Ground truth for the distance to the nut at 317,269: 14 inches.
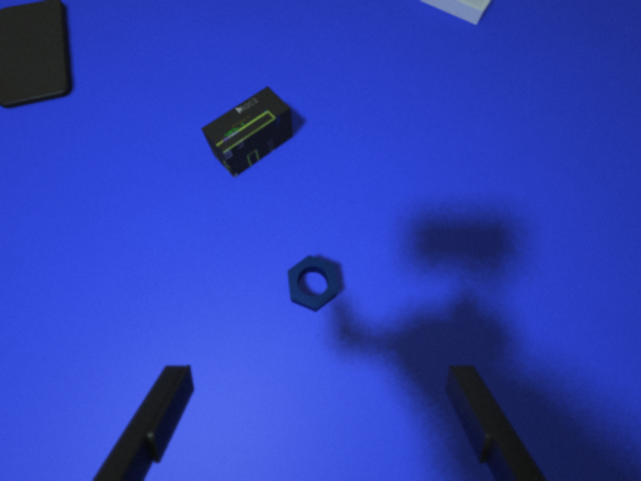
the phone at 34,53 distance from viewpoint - 18.2 inches
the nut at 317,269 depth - 14 inches
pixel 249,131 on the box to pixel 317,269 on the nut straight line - 6.9 inches
